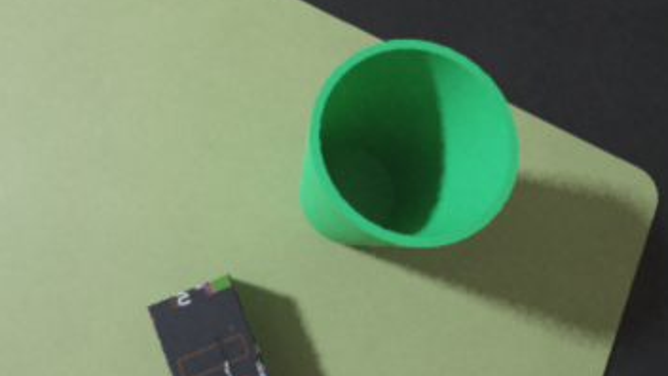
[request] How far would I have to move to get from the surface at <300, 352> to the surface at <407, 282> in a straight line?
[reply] 2.3 inches
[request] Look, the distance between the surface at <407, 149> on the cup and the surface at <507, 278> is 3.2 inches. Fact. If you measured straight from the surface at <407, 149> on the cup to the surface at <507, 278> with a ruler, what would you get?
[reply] 3.2 inches
